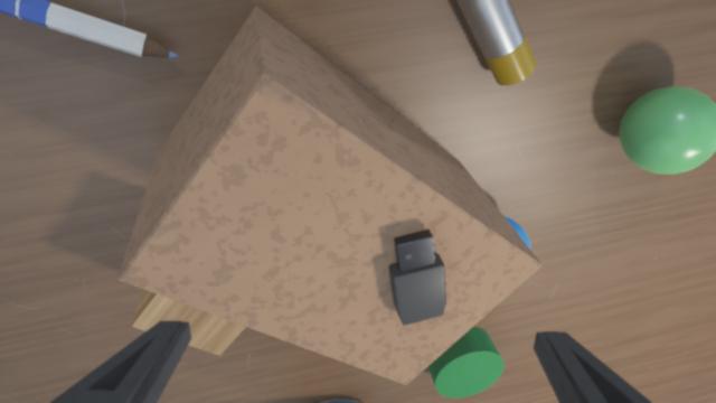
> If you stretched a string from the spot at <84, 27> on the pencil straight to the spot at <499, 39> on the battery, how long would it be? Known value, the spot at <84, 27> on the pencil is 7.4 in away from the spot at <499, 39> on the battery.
7.4 in
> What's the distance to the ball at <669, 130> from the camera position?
around 10 in
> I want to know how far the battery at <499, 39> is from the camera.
around 8.9 in
